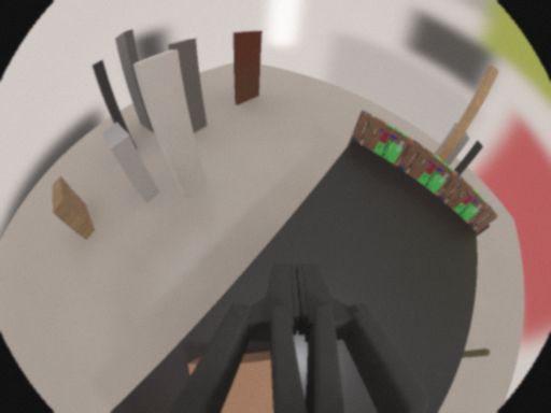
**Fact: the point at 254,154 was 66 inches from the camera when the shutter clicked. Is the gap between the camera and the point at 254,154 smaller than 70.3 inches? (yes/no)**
Yes.

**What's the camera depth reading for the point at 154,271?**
39.8 inches.

